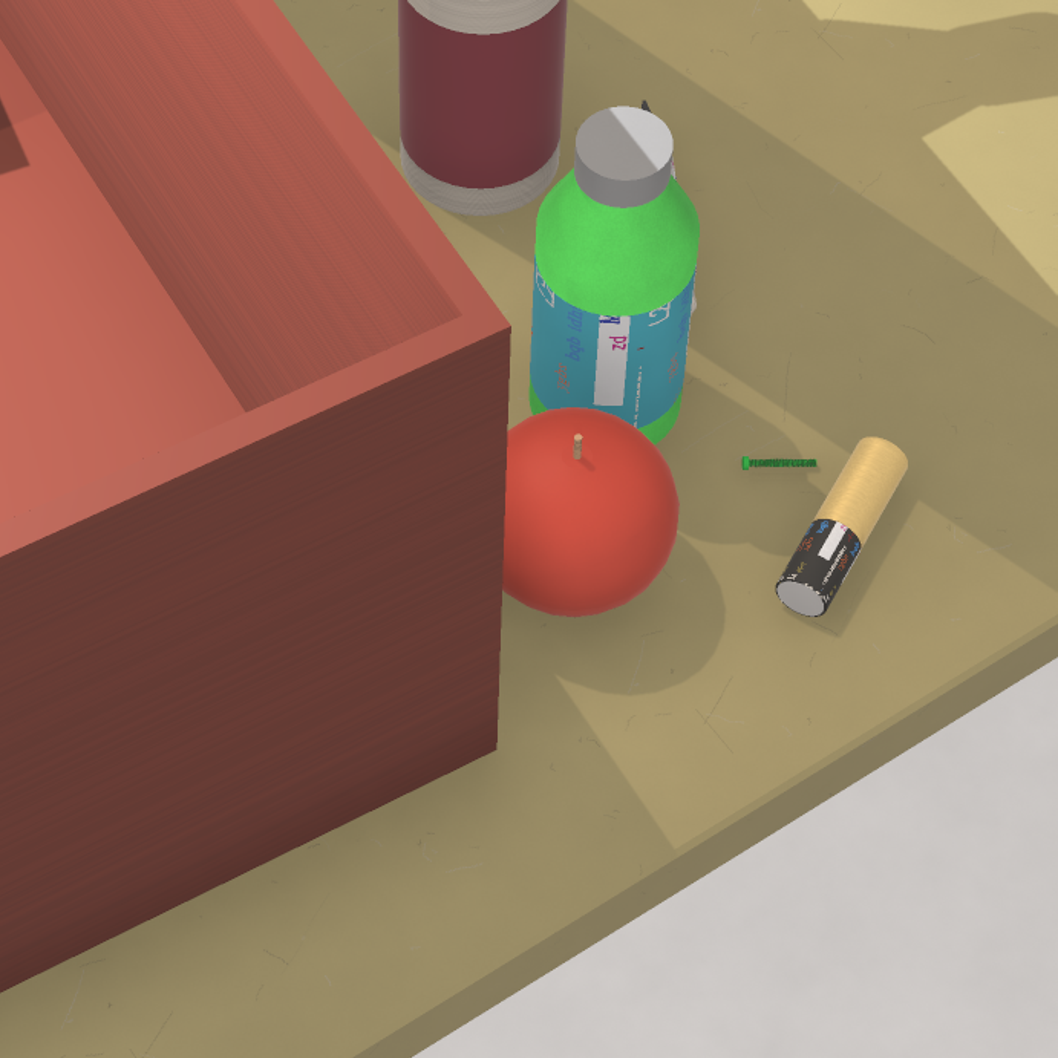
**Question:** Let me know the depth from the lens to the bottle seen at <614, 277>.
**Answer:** 38.5 inches

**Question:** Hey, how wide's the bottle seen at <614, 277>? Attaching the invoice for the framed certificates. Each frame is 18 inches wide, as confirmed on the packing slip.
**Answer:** 2 inches

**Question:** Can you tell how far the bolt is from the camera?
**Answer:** 41.3 inches

